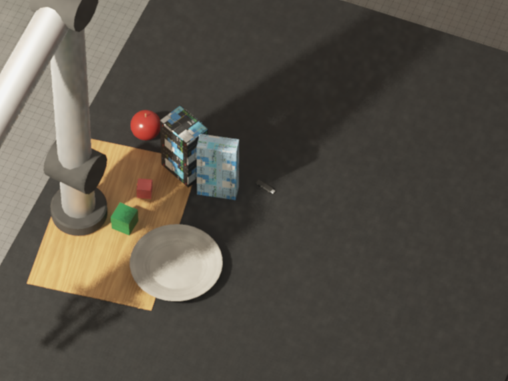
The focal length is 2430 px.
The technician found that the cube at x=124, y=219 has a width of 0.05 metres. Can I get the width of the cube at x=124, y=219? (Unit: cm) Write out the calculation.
Actual size = 5.0 cm (given)
There's nothing to calculate: the width is 5.0 cm.
